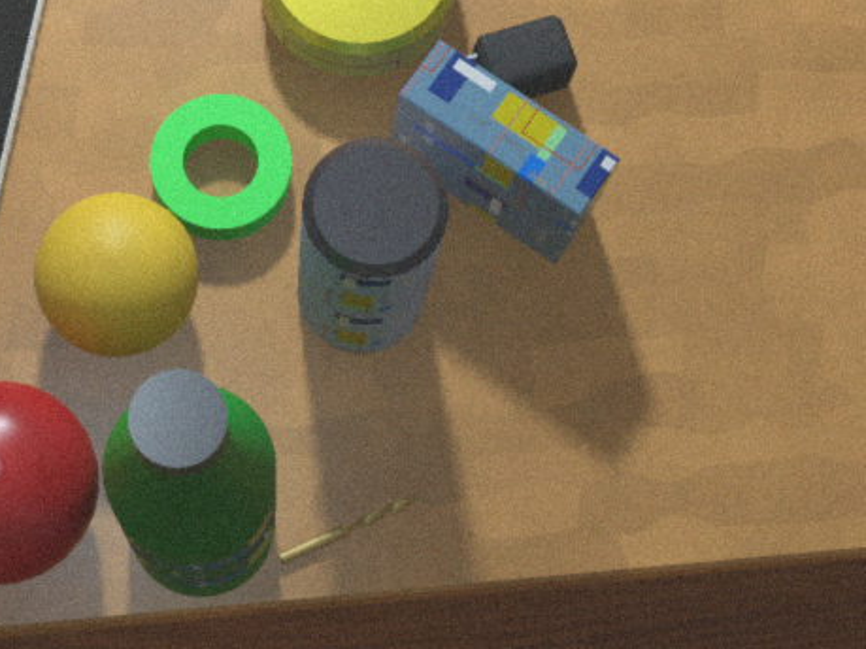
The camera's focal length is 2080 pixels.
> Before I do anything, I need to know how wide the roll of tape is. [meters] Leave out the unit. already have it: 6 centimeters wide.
0.06
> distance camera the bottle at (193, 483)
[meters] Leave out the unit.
0.681
